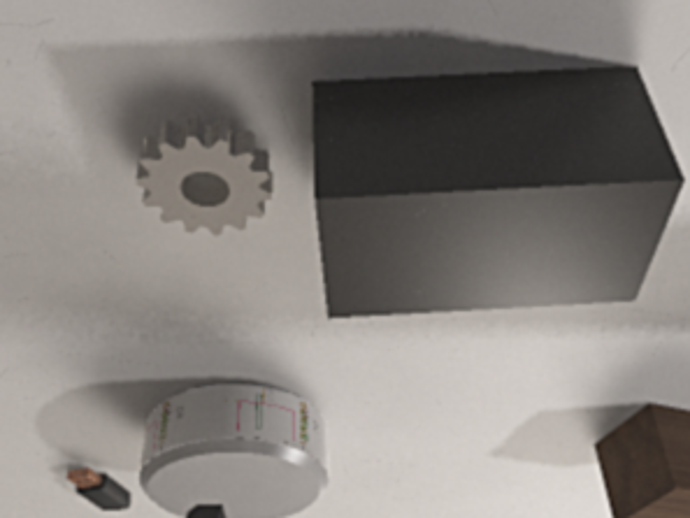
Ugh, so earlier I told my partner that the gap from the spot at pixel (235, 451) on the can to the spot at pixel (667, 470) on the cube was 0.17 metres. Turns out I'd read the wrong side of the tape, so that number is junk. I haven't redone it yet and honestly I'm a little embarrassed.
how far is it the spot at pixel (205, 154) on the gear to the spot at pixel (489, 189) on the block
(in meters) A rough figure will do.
0.09 metres
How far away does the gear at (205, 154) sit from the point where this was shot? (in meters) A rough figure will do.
0.23 metres
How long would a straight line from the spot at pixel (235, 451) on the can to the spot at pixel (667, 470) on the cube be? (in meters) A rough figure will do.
0.2 metres
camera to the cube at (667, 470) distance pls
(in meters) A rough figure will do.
0.35 metres
